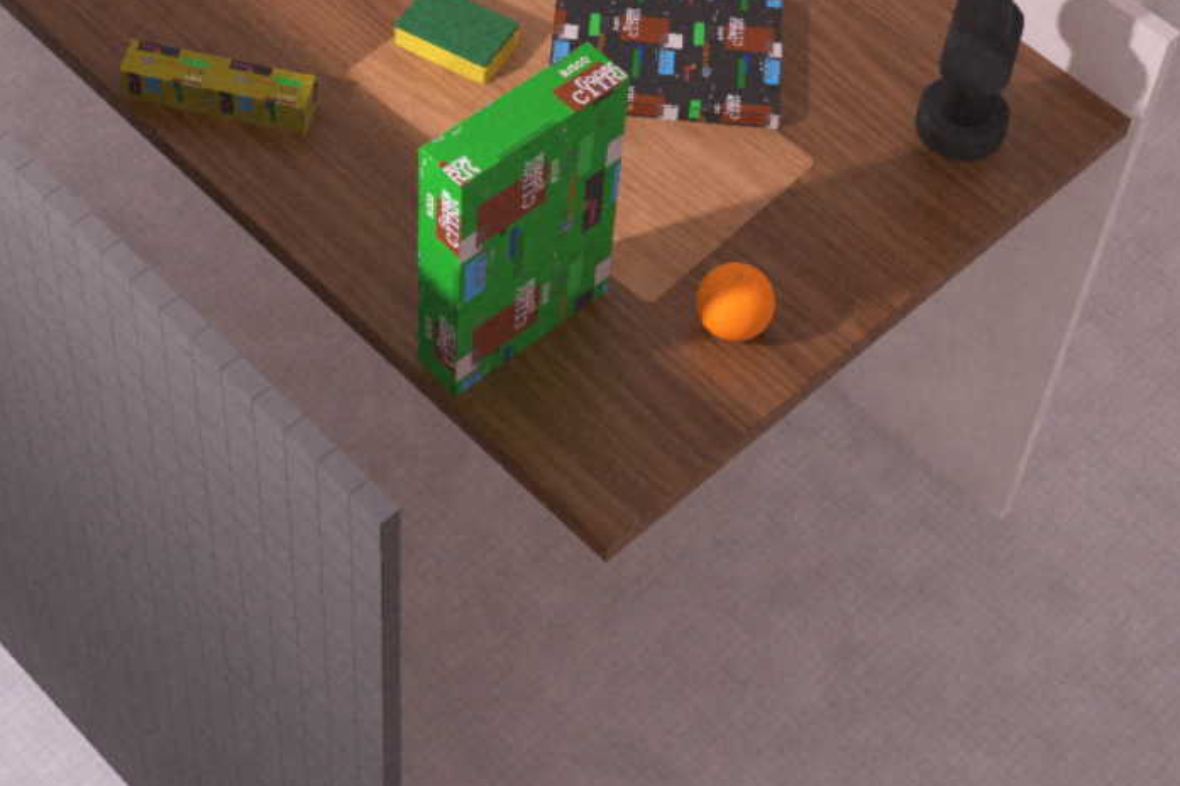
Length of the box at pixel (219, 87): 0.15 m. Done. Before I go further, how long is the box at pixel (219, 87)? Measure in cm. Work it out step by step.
Real size = 15.0 cm (given)
No estimate is needed, so the answer is 15.0 cm.
